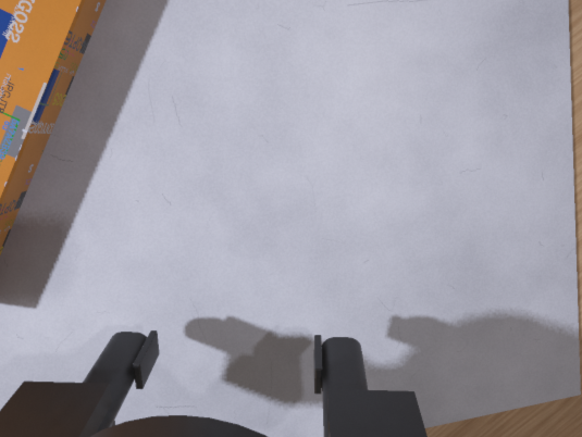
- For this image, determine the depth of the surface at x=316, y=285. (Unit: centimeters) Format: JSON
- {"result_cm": 20.5}
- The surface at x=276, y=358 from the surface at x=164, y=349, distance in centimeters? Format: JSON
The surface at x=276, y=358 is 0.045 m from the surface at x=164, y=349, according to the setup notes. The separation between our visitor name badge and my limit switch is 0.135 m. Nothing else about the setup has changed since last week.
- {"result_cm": 4.5}
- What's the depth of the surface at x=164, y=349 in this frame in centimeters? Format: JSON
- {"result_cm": 20.1}
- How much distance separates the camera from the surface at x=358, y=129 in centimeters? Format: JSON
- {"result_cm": 19.7}
